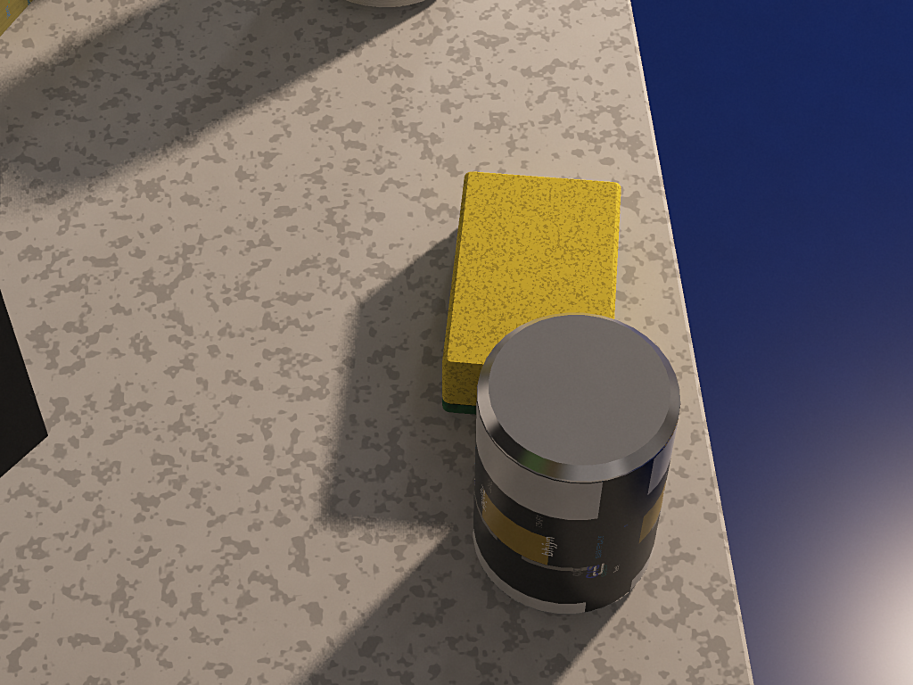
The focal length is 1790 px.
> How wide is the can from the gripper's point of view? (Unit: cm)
~7.1cm
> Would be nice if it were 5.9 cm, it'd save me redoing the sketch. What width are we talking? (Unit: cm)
~7.1cm
